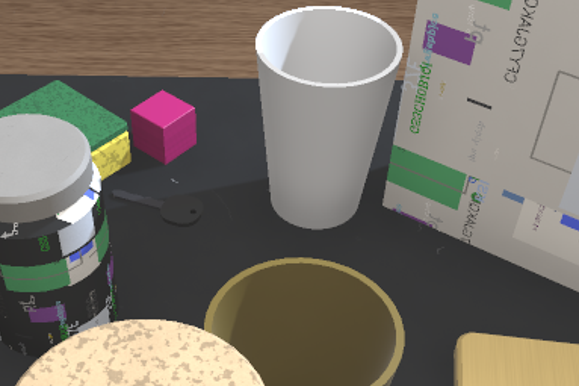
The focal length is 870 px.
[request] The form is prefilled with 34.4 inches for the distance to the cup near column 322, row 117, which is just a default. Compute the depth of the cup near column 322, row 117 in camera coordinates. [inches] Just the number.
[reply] 17.3
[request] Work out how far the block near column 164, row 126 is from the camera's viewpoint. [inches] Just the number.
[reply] 20.8
